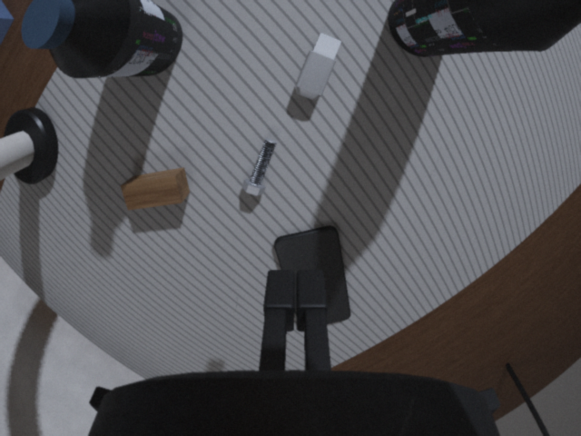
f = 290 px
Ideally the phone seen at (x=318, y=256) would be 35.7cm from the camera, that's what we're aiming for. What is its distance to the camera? 30.4cm
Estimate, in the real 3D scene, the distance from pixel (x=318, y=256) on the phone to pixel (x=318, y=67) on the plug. 18.9cm
